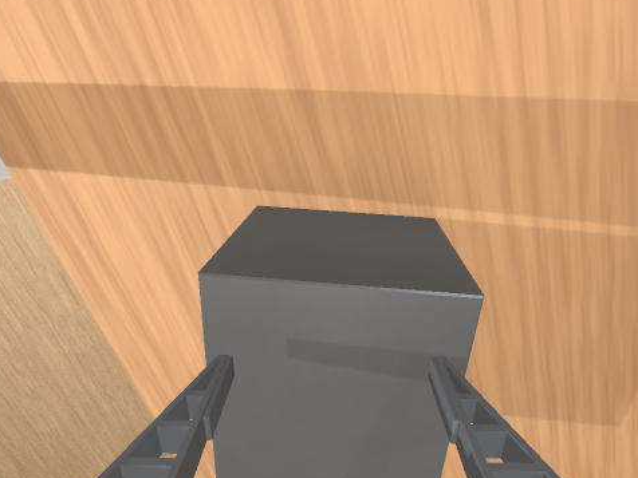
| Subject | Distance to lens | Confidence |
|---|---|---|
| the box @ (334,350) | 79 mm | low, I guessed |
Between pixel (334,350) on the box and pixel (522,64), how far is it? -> 161 mm
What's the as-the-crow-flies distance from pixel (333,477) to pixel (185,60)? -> About 213 mm apart.
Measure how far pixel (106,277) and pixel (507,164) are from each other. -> Looks like 252 mm.
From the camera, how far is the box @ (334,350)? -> It's 139 mm away.
